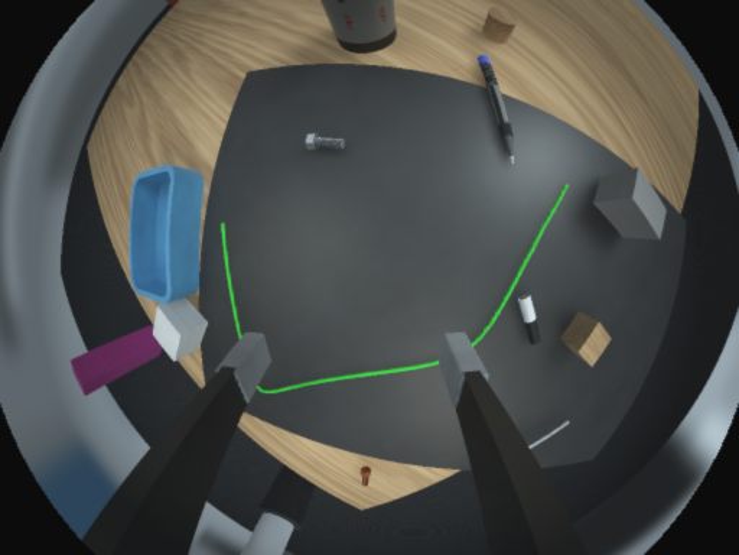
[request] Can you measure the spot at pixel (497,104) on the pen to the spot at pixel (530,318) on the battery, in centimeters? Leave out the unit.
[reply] 17
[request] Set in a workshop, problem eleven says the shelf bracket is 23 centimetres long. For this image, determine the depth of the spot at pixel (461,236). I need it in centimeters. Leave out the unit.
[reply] 17
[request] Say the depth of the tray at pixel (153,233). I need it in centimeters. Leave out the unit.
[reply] 21
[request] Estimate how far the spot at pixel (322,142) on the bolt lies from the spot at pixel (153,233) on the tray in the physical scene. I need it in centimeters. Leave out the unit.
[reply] 23
